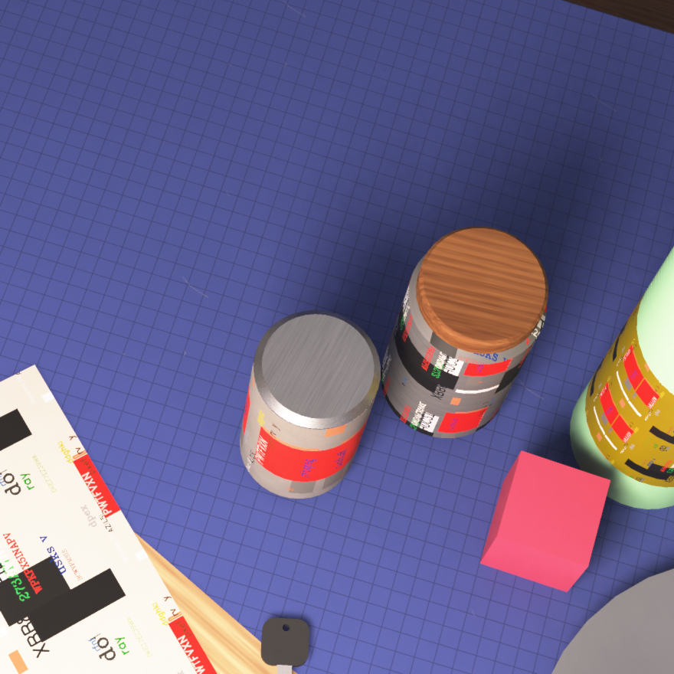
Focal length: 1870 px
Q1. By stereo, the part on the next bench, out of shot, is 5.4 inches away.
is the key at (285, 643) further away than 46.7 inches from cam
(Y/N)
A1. N

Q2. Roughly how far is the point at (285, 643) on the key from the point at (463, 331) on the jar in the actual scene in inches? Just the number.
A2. 8

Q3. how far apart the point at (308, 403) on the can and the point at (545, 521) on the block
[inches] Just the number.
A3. 6.2

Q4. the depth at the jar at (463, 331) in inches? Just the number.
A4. 37.7

